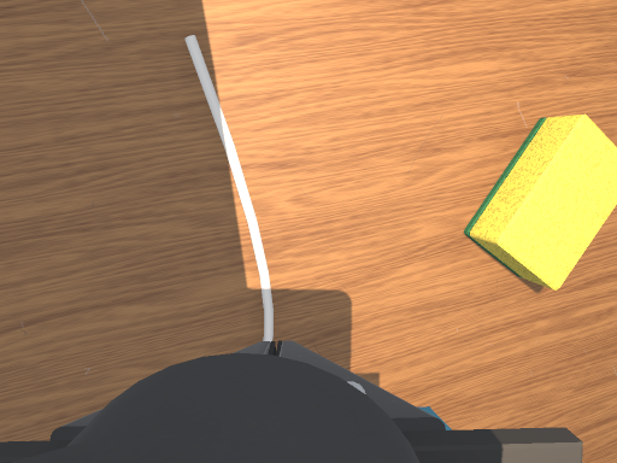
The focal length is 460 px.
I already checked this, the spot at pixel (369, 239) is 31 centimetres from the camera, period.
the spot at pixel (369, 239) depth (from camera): 31 centimetres.
